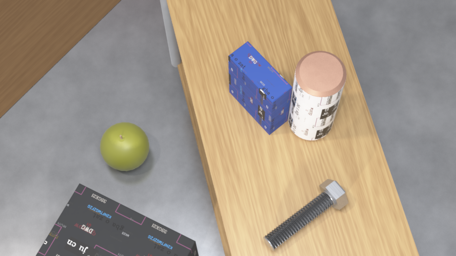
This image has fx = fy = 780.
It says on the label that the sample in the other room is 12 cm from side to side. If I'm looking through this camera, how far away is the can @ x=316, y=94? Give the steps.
Actual size ≈ 5.2 cm
Edges: (292, 89), (339, 102)
Apparent size = √((339 − 292)² + (102 − 89)²) = 49 px
Depth = focal length × actual size ÷ apparent size = 780 × 5.2 ÷ 49 = 82.8 cm
